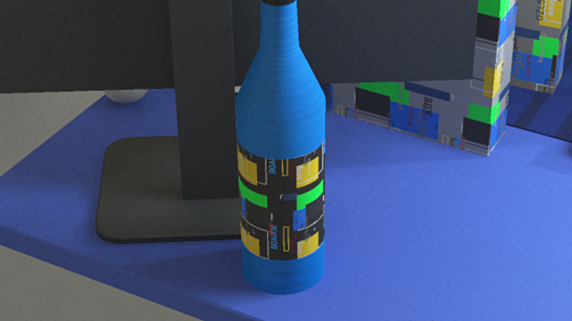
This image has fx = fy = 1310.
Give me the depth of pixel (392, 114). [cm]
approx. 139.5 cm
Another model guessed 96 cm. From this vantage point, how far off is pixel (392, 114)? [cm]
approx. 139.5 cm
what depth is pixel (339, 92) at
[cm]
approx. 141.6 cm
